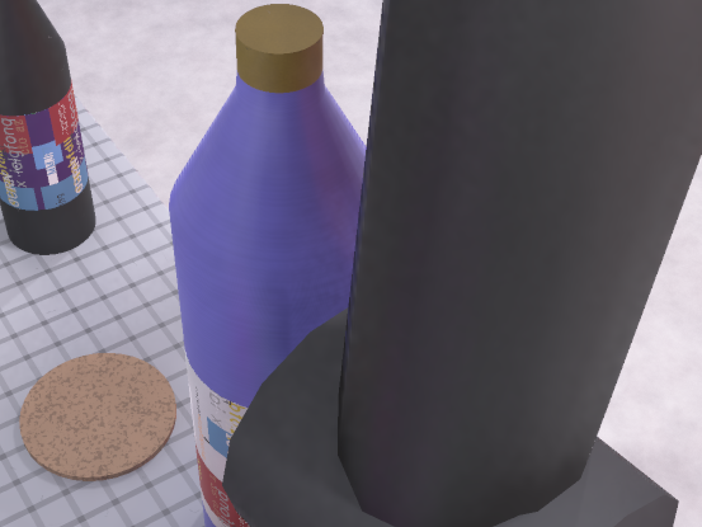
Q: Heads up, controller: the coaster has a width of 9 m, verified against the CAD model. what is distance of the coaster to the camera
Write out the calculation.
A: 9 m can't be right, so I'll go by the picture.
Actual span ~ 9.0 cm
Edge pixels: (20, 417), (175, 417)
Span in pixels = 175 - 20 = 155 px
Focal length ~ 1140 px
Depth = focal length * actual span / span in pixels = 1140 * 9.0 / 155 = 66.2 cm
